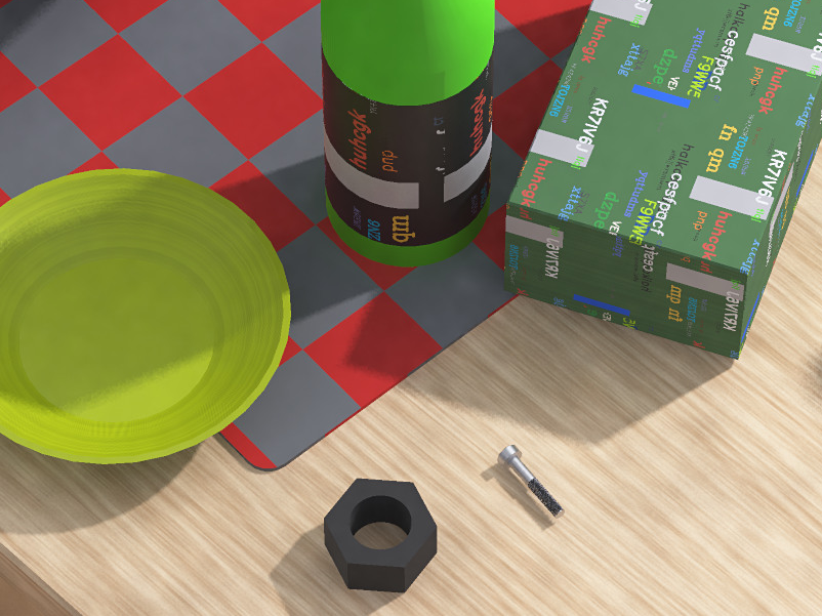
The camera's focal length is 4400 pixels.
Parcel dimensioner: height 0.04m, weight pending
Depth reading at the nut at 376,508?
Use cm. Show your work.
Physical size ≈ 4.4 cm
Edge pixels: (324, 531), (436, 539)
Size in the image = √((436 − 324)² + (539 − 531)²) = 112 px
Depth = focal length × physical size ÷ size in the image = 4400 × 4.4 ÷ 112 = 172.9 cm
